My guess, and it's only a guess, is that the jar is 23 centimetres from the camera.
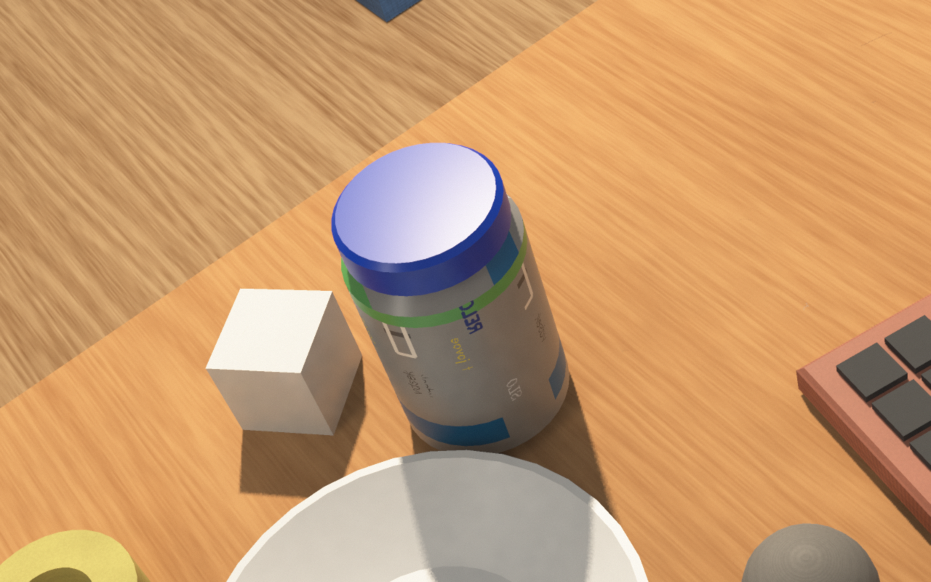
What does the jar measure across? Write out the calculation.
Depth: about 47.4 cm
Edge pixels: (366, 328), (538, 271)
Span in the image = sqrt((538 - 366)^2 + (328 - 271)^2) = 181 px
Focal length: about 1480 px
Physical span = depth * span in the image / focal length = 47.4 * 181 / 1480 = 5.8 cm
